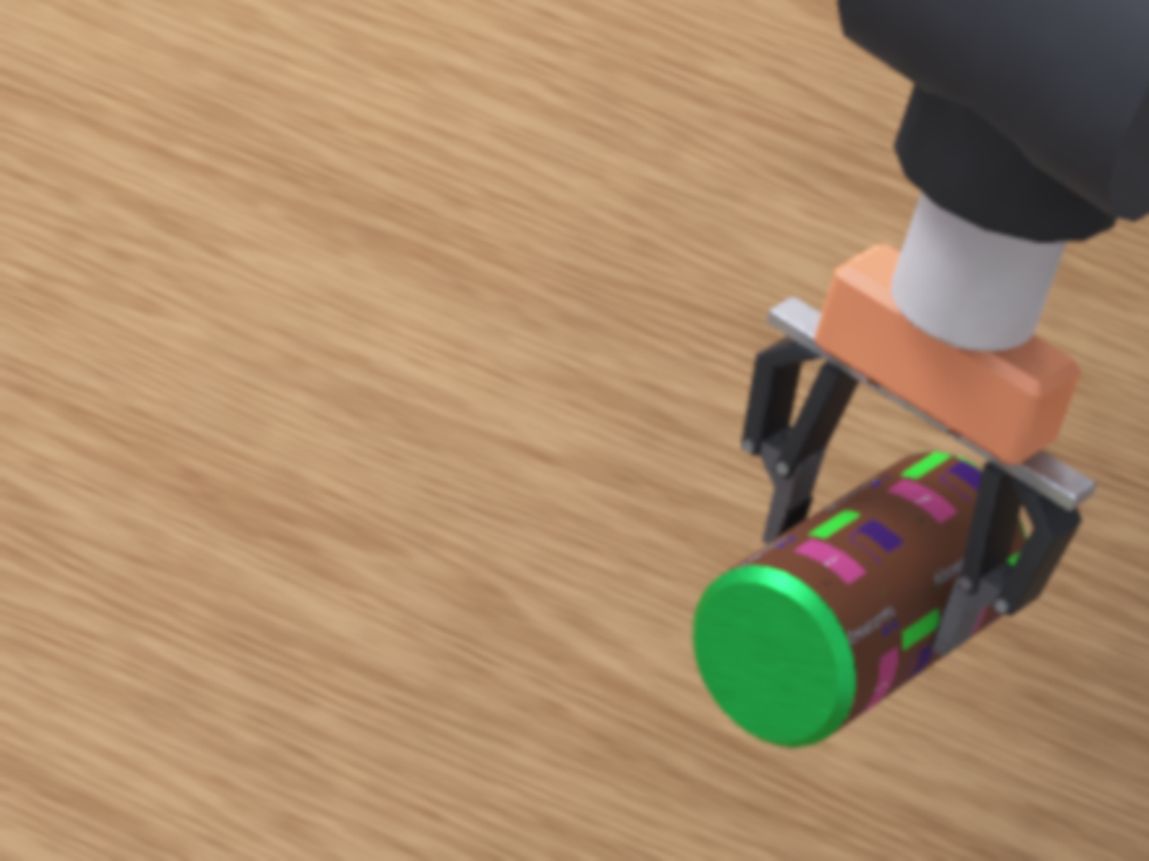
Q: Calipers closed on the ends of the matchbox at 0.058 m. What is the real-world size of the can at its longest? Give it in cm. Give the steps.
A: Distance from the camera ≈ 208.8 cm
Opposite edges: (713, 695), (966, 532)
Size in the image = √((966 - 713)² + (695 - 532)²) = 301 px
Focal length ≈ 6100 px
True size = distance from the camera · size in the image / focal length = 208.8 · 301 / 6100 = 10.3 cm
